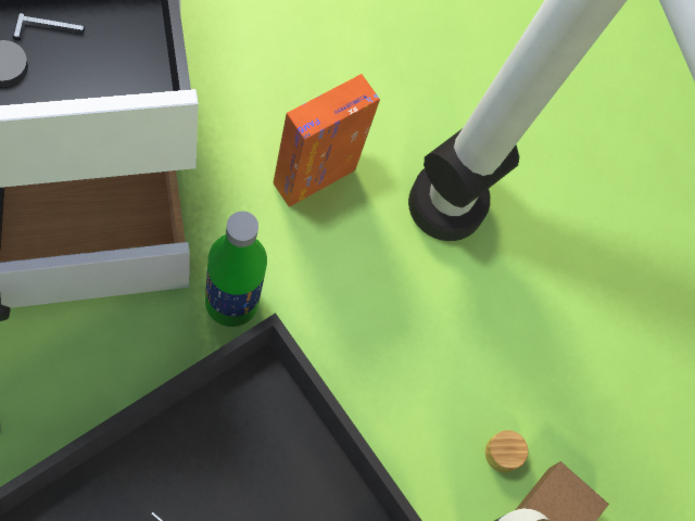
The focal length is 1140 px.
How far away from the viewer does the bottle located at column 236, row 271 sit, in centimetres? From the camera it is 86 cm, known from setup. 86
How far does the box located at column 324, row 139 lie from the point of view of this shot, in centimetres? 91.6
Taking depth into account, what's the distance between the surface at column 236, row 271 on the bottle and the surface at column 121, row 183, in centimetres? 19.4
